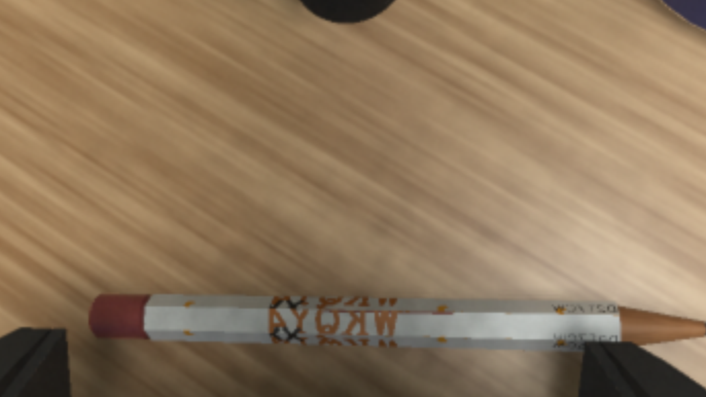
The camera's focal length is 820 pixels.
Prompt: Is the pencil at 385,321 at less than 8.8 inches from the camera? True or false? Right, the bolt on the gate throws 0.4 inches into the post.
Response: true

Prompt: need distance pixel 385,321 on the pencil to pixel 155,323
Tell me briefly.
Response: Straight line: 1.9 inches.

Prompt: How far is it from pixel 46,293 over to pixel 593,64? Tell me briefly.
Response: Approximately 5.1 inches.

